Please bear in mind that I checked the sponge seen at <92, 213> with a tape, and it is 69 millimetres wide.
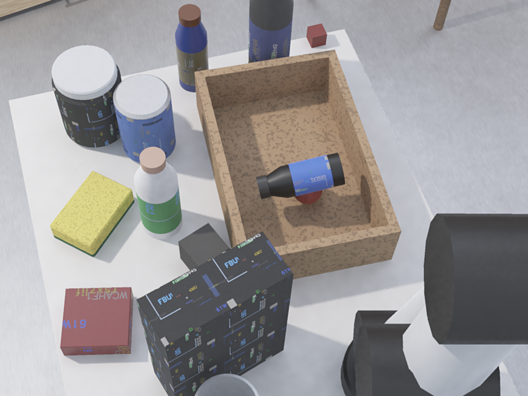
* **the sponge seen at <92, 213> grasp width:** 69 millimetres.
